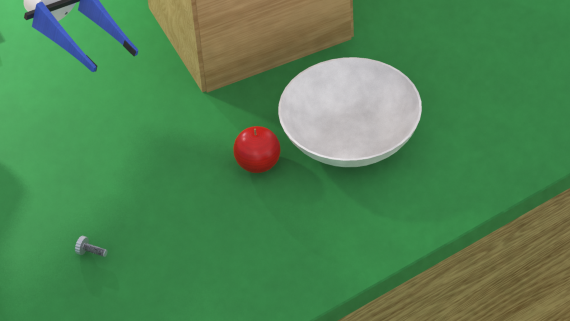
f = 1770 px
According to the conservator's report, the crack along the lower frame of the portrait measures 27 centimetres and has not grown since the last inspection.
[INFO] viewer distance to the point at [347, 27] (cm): 247
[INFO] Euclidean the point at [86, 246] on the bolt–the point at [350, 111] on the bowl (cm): 41
